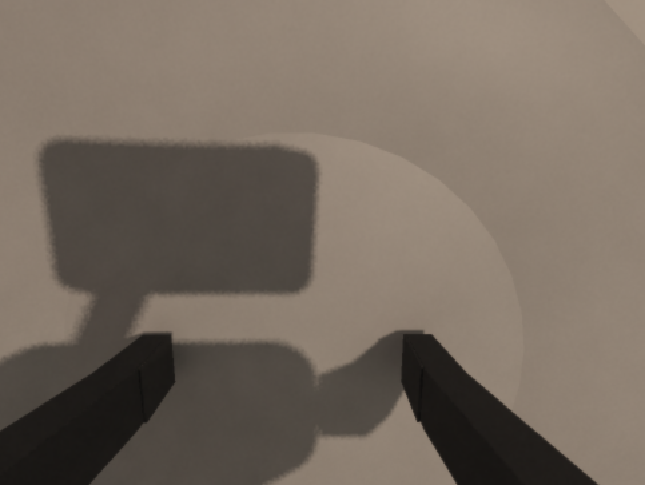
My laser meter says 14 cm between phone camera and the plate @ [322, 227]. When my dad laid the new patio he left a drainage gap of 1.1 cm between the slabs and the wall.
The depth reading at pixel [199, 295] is 14.4 cm.
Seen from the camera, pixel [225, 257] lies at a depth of 14.1 cm.
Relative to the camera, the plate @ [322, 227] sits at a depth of 14 cm.
